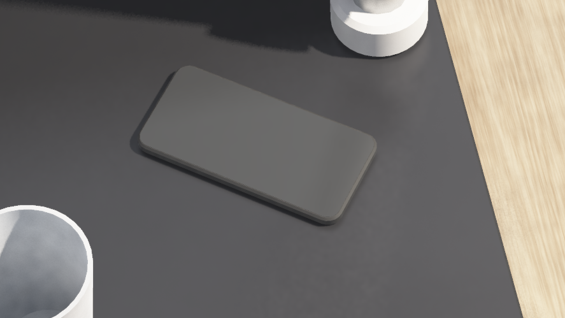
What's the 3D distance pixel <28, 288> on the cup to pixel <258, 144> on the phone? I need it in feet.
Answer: 0.6 feet
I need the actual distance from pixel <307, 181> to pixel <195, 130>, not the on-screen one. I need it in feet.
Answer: 0.3 feet
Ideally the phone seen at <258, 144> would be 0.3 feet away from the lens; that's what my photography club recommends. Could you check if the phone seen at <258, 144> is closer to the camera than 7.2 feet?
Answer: yes
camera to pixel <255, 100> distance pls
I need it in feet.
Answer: 4.9 feet
